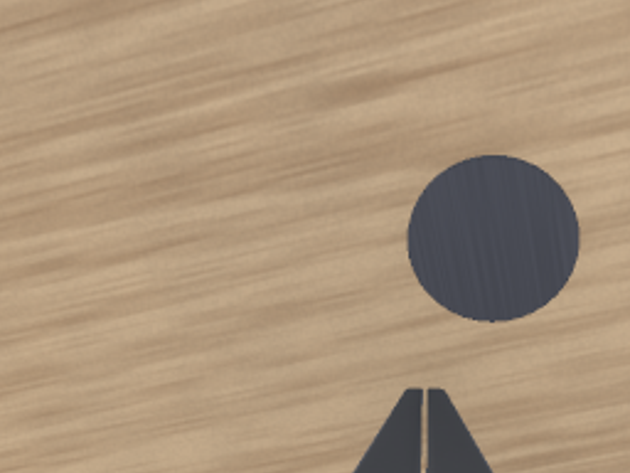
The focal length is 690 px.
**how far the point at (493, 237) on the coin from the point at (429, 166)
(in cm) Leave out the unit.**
1.4

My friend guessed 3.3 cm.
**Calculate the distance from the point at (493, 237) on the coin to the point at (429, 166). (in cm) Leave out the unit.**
1.4

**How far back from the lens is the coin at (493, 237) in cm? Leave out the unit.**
9.9

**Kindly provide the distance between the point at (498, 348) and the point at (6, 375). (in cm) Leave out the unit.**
8.2

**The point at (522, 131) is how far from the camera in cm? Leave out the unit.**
9.6

